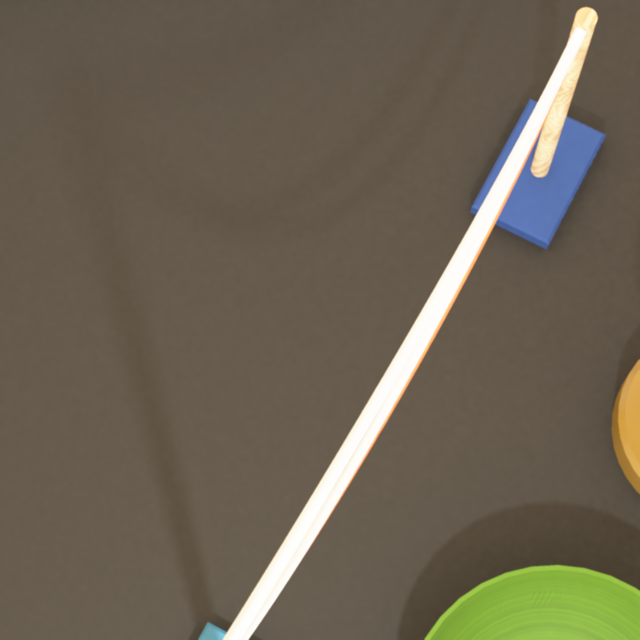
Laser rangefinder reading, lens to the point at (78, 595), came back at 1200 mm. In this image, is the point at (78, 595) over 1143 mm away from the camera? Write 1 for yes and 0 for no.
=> 1
